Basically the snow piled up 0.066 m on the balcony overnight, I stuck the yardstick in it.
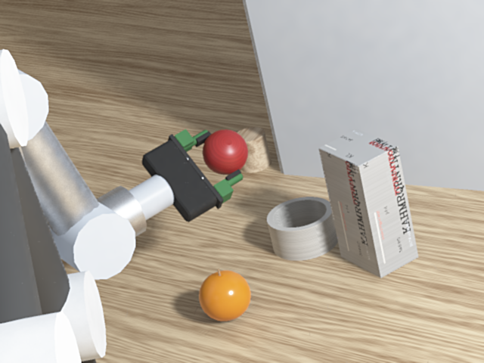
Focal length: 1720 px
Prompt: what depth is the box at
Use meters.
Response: 2.24 m

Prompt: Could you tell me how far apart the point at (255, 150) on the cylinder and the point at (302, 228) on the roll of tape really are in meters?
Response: 0.3 m

